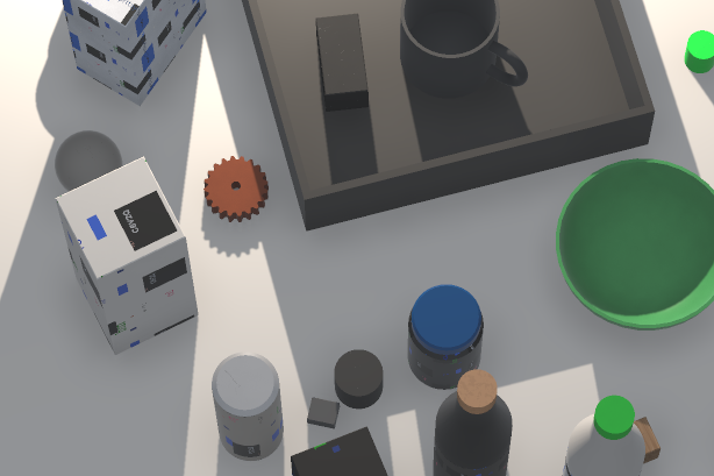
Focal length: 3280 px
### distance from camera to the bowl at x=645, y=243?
2.75 m

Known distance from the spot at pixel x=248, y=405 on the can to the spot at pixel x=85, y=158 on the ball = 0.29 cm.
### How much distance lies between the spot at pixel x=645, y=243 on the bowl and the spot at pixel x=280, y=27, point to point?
0.37 m

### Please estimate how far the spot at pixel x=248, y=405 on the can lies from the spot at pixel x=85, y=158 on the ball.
Roughly 0.29 m. The 0.29 cm figure must have the wrong number or unit.

